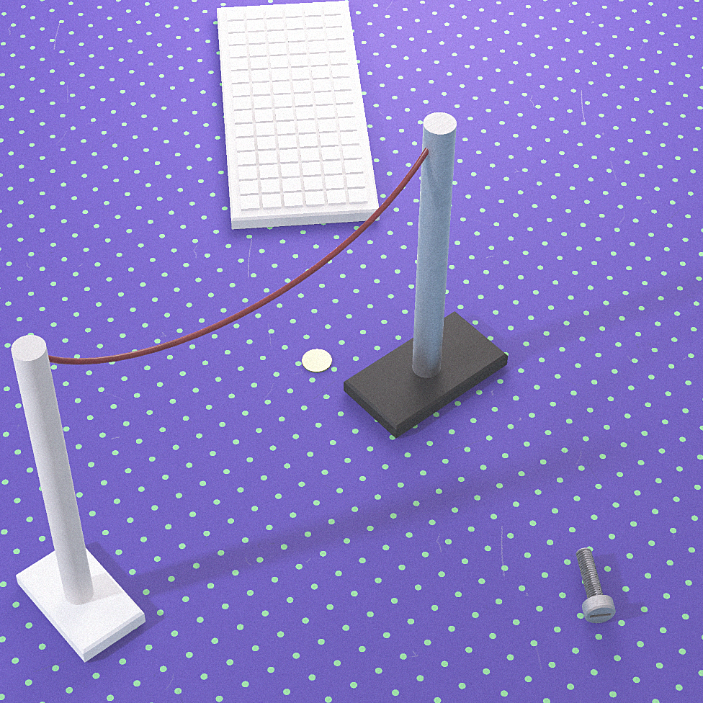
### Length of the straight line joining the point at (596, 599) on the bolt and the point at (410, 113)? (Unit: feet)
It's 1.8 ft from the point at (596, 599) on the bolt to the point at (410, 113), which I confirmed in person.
1.8 ft, going by the figure you gave.

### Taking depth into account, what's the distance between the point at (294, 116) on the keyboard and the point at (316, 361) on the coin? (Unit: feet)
It comes to 0.9 ft.

